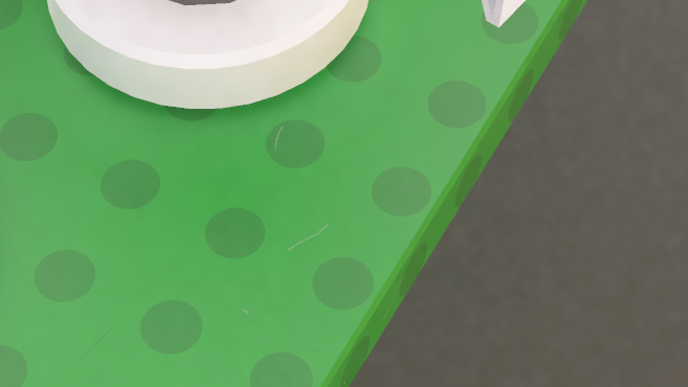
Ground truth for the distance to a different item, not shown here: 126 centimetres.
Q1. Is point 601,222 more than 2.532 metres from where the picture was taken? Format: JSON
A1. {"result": false}

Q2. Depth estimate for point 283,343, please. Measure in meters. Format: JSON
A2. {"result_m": 0.889}

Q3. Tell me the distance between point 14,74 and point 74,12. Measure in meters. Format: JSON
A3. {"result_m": 0.044}

